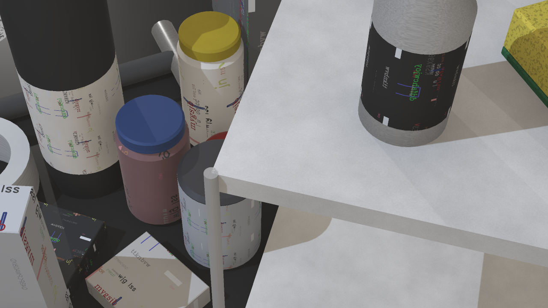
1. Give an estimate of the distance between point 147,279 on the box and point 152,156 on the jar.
About 111 millimetres, straight-line.
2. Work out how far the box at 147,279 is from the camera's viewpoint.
It's 743 millimetres away.
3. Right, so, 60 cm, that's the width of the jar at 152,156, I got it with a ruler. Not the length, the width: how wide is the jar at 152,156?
About 60 millimetres, going by the photo. Is 60 cm a typo?
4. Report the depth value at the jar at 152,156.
Depth: 732 millimetres.
